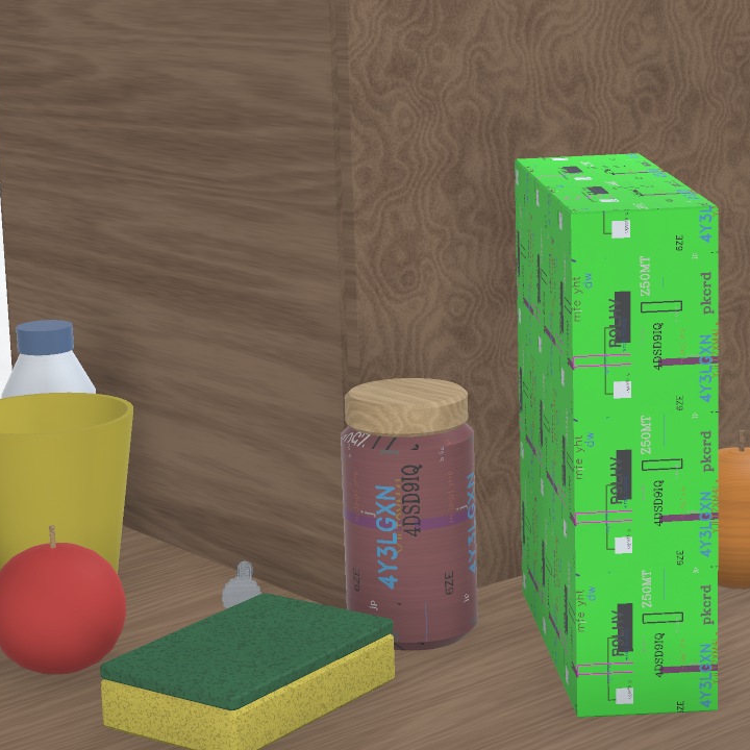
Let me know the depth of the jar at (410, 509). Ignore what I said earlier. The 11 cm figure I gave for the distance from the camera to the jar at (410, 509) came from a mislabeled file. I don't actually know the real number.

Approx. 103 cm

